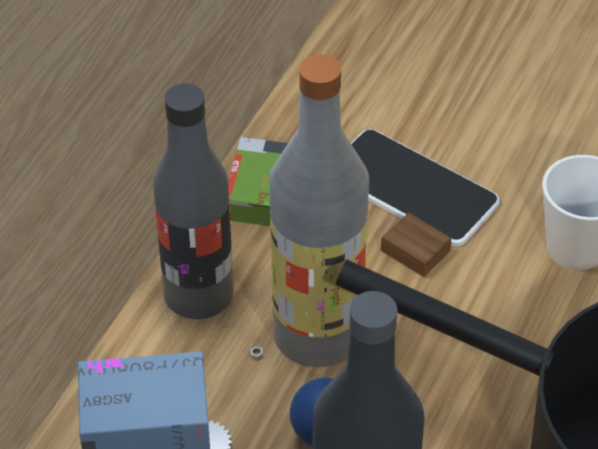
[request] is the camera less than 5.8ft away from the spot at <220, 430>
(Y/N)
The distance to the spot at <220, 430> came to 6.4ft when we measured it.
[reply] N
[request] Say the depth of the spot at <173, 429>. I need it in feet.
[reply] 5.6ft.
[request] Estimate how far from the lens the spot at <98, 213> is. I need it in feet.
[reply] 12.9ft from the camera.
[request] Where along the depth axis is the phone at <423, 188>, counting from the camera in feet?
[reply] The depth is 7.2ft.
